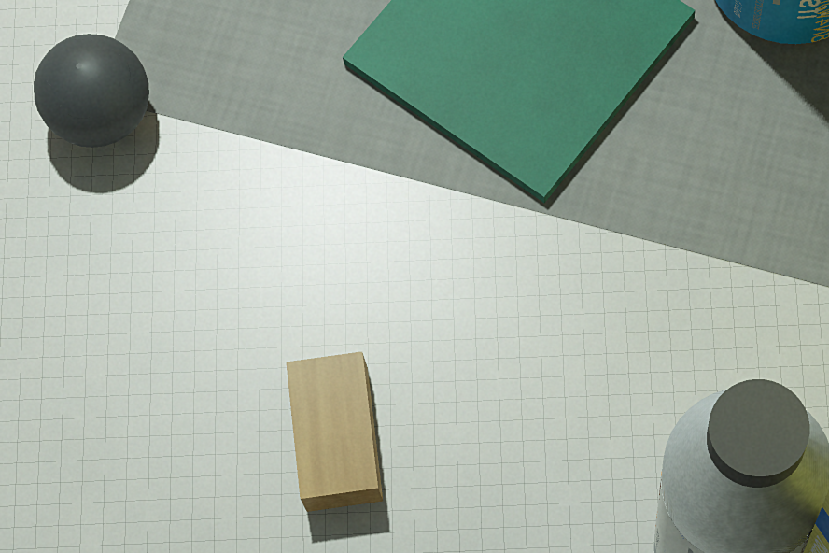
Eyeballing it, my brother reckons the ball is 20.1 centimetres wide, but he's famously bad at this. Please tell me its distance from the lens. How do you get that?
Real span ≈ 4.2 cm
Opposite edges: (50, 49), (132, 131)
Apparent span = sqrt((132 - 50)^2 + (131 - 49)^2) = 116 px
Focal length ≈ 2170 px
Depth = focal length * real span / apparent span = 2170 * 4.2 / 116 = 78.6 cm
